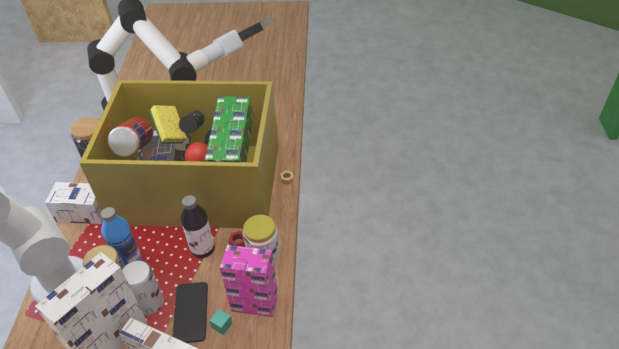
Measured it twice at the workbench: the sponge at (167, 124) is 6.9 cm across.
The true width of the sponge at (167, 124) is 6.9 cm.
